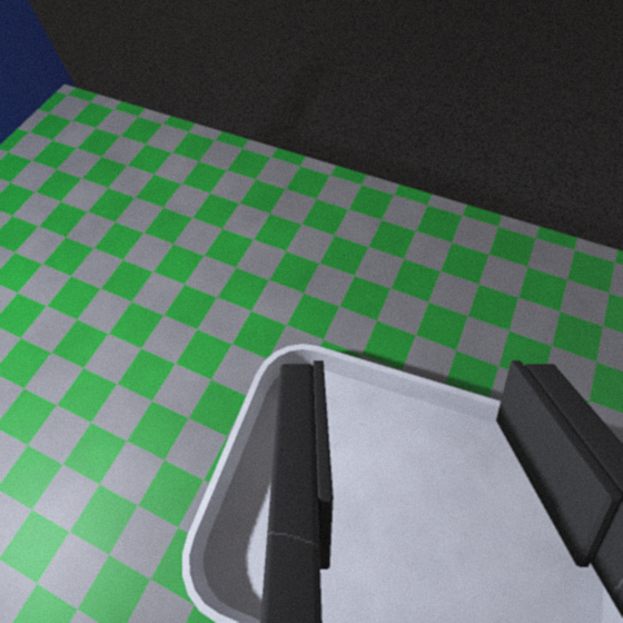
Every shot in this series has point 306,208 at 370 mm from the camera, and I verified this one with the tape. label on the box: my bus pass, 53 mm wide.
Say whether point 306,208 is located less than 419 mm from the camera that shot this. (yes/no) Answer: Yes.
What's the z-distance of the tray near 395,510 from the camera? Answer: 259 mm.
